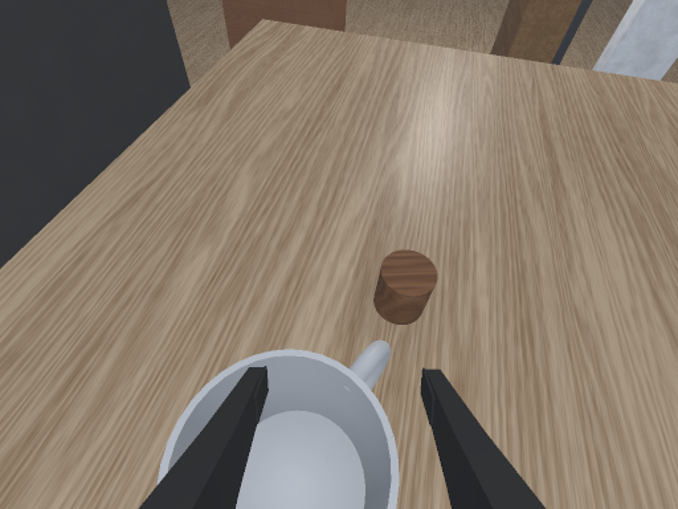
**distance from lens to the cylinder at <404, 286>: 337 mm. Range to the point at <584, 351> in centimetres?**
About 36.8 cm

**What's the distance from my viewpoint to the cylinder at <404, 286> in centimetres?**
33.7 cm

